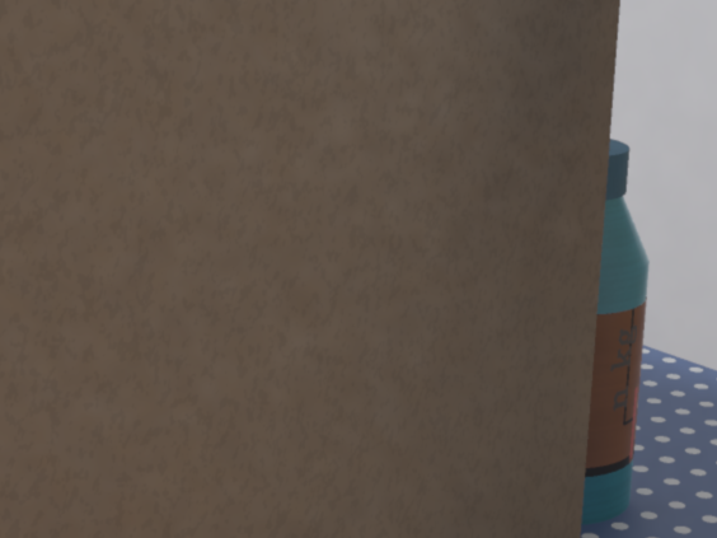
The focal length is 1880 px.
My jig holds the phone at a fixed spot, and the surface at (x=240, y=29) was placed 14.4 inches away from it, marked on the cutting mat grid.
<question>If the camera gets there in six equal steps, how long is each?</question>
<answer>That comes to 2.4 inches.</answer>
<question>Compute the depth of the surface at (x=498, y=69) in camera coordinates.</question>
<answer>18 inches from the camera.</answer>
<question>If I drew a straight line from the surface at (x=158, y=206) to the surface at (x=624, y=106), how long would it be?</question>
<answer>It comes to 130.8 inches.</answer>
